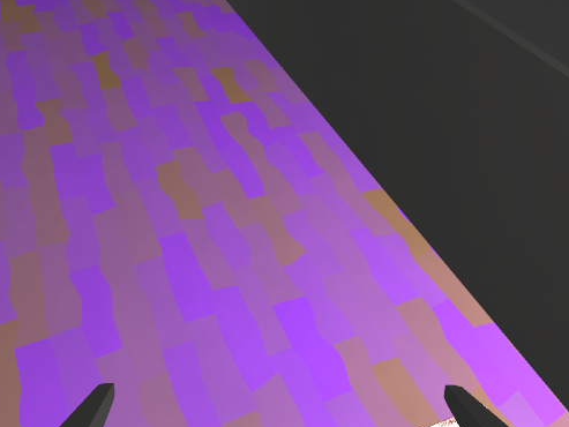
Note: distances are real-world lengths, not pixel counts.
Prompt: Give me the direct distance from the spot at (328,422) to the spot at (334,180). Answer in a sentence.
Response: In the real scene, the spot at (328,422) and the spot at (334,180) are separated by 26.5cm, point to point.

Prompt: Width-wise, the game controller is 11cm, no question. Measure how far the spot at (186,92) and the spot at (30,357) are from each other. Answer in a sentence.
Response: Measured in 3D, the distance from the spot at (186,92) to the spot at (30,357) is 37.8cm.

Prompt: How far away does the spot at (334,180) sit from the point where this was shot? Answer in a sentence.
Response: The camera is separated from the spot at (334,180) by 51.6cm.

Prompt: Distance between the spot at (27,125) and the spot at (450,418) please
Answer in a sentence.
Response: From the spot at (27,125) to the spot at (450,418) it is 53.9cm.

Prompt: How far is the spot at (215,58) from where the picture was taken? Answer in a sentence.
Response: The distance between the lens and the spot at (215,58) is 64.4cm.

